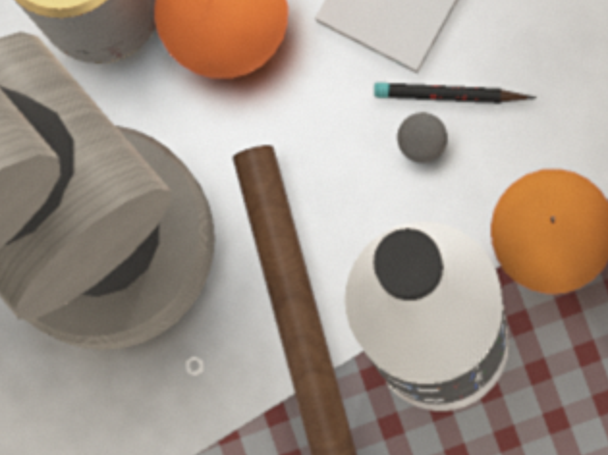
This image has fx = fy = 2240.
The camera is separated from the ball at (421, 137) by 50 in.
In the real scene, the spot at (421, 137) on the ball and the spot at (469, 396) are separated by 6 in, point to point.
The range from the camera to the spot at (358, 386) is 50 in.
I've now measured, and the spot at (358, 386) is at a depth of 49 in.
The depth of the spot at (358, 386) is 49 in.
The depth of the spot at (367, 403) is 49 in.
